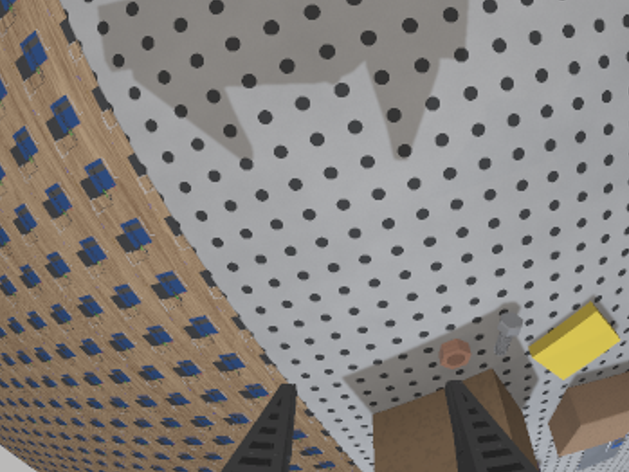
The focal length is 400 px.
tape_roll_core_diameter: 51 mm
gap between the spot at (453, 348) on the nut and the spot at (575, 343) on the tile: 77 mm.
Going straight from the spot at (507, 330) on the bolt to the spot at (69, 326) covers 1595 mm.
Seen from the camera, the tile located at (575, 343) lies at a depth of 187 mm.
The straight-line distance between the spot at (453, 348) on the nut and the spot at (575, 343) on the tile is 77 mm.
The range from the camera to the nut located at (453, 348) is 193 mm.
